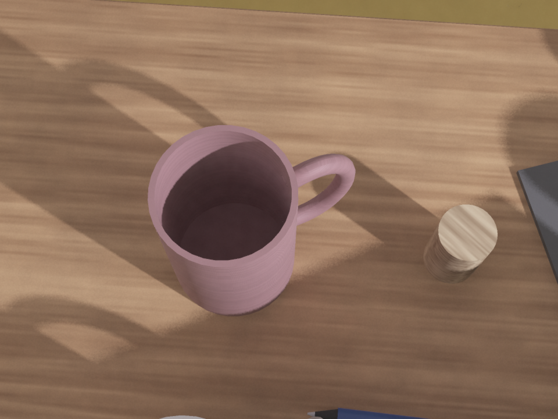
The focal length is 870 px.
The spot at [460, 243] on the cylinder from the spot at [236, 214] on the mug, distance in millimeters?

130 millimetres

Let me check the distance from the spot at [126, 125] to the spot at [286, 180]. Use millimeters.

150 millimetres

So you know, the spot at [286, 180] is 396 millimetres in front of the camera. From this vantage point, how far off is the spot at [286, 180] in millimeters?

396 millimetres

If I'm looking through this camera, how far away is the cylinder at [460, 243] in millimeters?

431 millimetres

